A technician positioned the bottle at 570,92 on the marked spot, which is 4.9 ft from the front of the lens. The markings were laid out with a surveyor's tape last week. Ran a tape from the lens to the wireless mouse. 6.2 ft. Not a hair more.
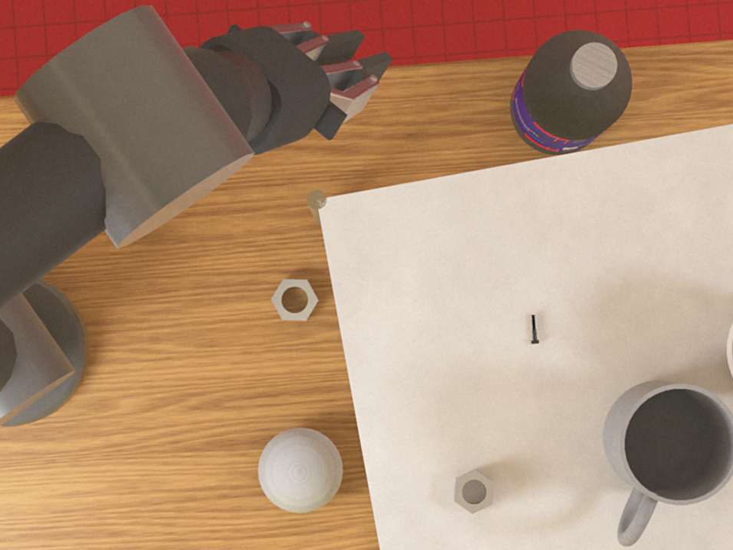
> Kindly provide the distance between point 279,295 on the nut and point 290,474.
I get 0.4 ft.
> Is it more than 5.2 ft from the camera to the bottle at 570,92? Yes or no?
no
